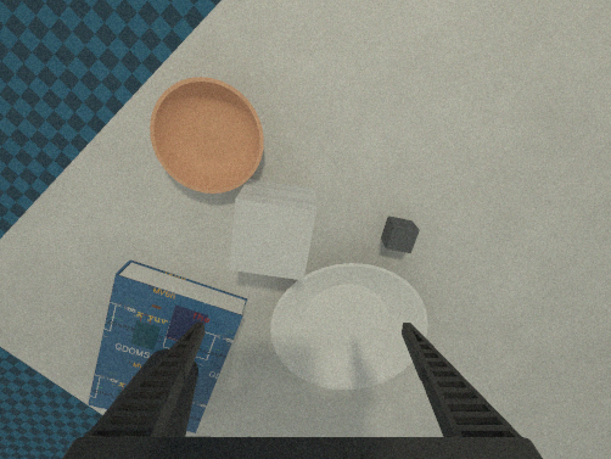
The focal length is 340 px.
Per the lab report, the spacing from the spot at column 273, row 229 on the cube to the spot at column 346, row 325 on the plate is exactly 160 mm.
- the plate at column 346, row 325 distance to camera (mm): 356
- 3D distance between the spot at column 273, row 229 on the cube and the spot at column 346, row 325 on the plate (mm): 160
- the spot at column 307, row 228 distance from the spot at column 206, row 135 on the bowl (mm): 118
